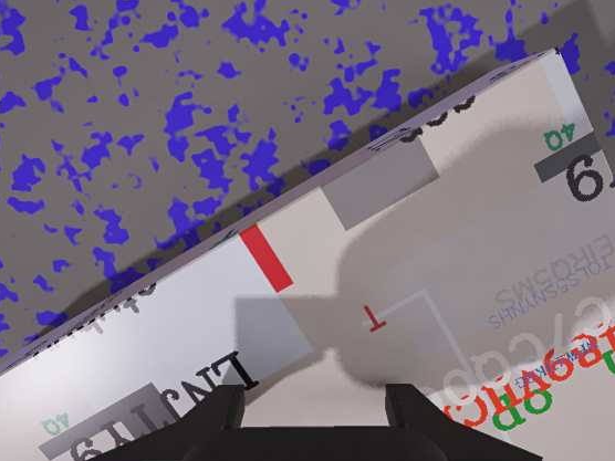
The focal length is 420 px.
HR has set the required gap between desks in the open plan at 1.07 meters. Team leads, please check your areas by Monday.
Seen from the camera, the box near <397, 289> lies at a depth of 0.145 meters.
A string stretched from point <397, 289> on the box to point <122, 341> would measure 0.096 meters.
